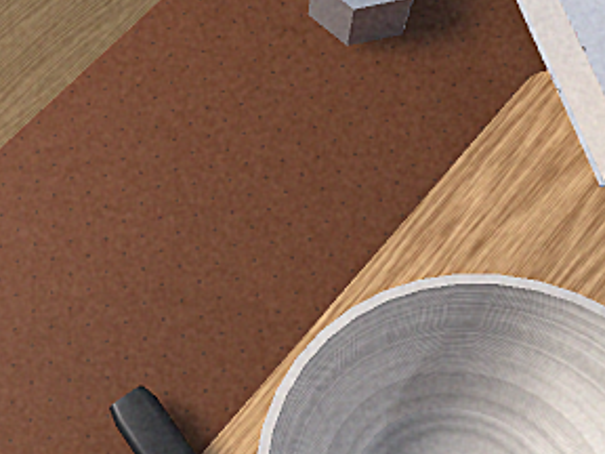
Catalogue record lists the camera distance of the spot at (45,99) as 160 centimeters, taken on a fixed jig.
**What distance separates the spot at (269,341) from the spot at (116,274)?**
7.6 centimeters

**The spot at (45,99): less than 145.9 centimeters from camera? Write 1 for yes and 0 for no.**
0

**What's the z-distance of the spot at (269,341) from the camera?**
33.1 centimeters

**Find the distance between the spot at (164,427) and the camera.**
29.2 centimeters

